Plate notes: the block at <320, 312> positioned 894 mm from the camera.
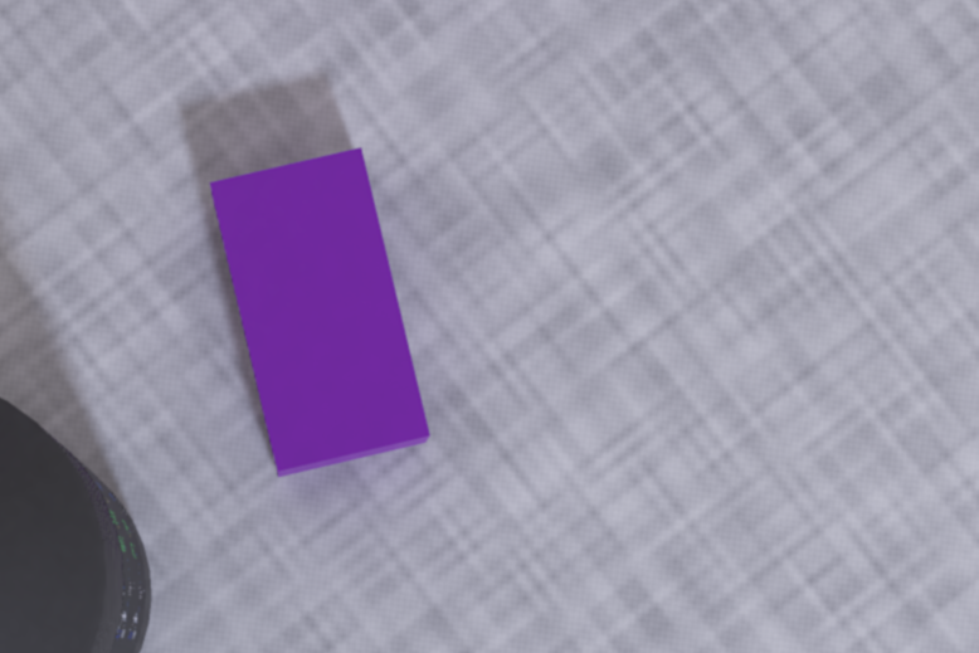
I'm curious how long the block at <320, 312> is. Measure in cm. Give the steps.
Depth = 89.4 cm (your figure)
Edges: (285, 165), (354, 458)
Apparent size = √((354 - 285)² + (458 - 165)²) = 301 px
Focal length ≈ 3190 px
True size = depth · apparent size / focal length = 89.4 · 301 / 3190 = 8.4 cm
